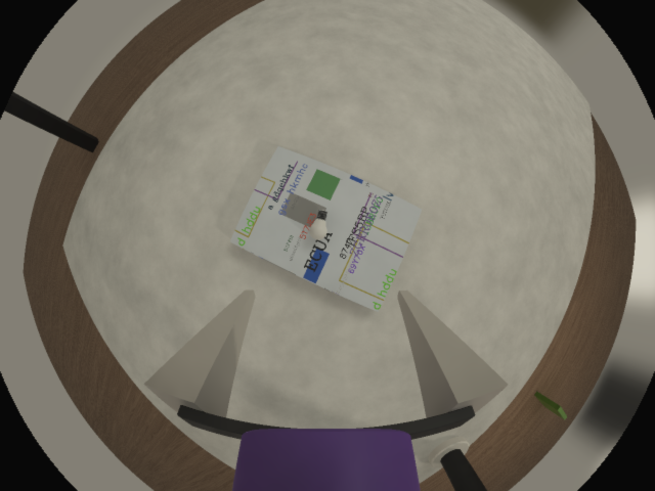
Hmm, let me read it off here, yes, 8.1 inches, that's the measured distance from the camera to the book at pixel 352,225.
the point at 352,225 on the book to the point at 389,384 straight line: 7.3 inches
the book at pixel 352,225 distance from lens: 8.1 inches
